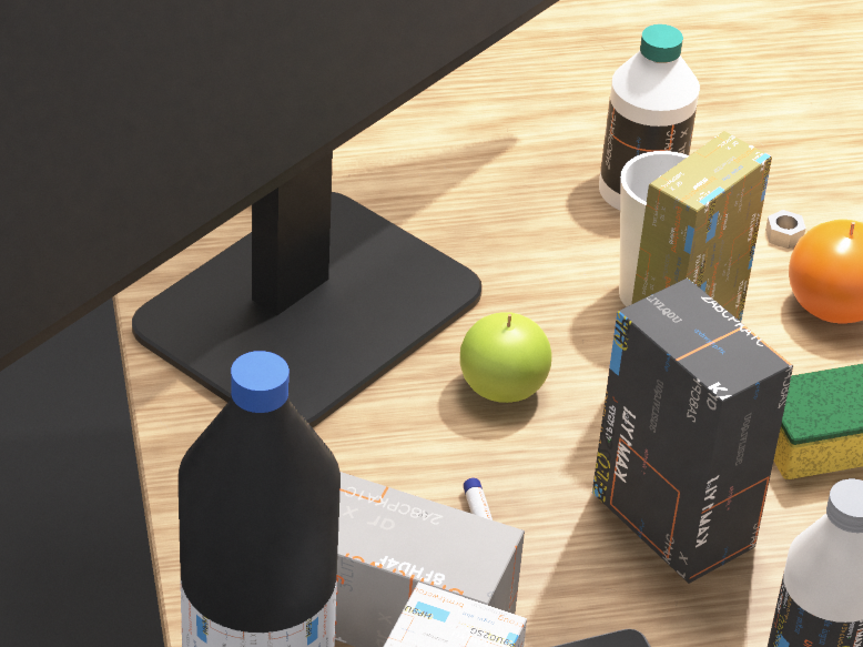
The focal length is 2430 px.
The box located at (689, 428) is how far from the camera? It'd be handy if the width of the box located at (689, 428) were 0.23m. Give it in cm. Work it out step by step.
True span ≈ 11.3 cm
Endpoints: (604, 413), (775, 449)
Apparent span = √((775 - 604)² + (449 - 413)²) = 175 px
Depth = focal length · true span / apparent span = 2430 · 11.3 / 175 = 156.9 cm
